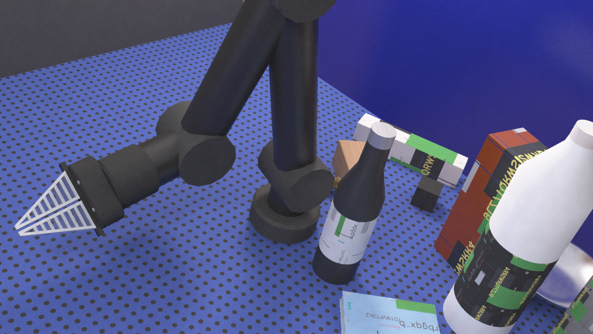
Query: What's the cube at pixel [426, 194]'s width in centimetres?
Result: 3.6 centimeters
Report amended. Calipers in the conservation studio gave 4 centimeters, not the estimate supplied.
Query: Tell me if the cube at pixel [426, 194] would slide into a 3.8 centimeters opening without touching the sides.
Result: no
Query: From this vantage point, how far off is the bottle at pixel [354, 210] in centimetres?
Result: 83.6 centimeters
